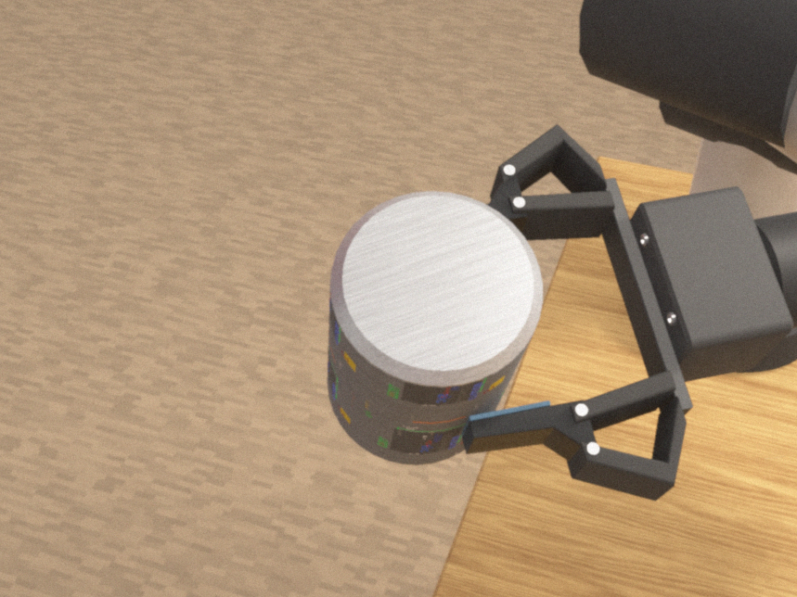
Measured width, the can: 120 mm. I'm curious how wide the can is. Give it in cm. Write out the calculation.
Physical size = 12.0 cm (your figure)
Answer: 12.0 cm
